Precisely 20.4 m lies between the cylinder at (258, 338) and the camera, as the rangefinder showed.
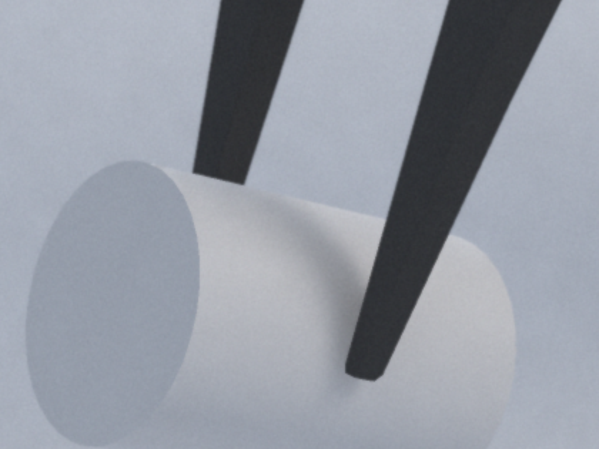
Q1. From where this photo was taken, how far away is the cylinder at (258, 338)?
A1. Roughly 20.4 inches. The 20.4 m figure must have the wrong number or unit.

